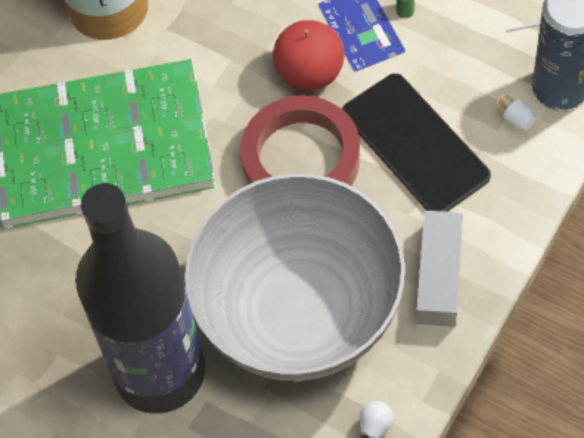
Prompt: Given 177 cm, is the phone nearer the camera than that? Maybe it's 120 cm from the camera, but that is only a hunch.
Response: yes

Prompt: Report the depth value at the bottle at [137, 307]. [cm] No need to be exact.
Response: 114 cm

